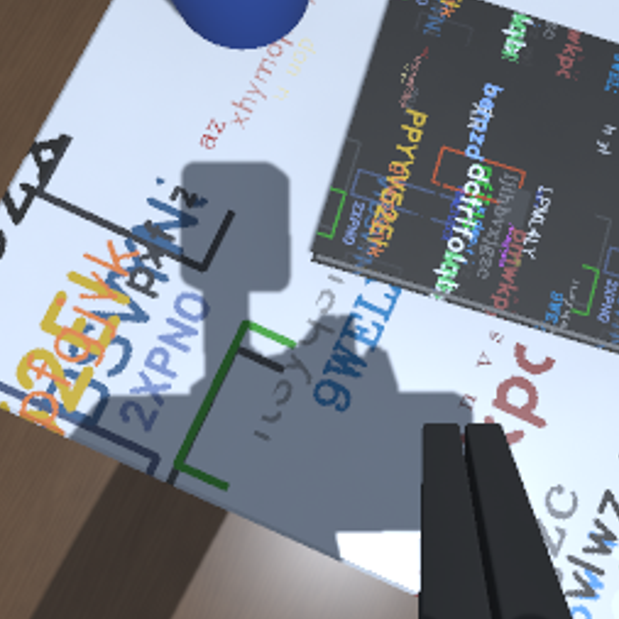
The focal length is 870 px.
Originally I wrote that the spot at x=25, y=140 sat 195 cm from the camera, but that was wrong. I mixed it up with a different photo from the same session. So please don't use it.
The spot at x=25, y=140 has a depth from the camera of 109 cm.
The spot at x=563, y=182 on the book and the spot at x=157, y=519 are 79 cm apart.
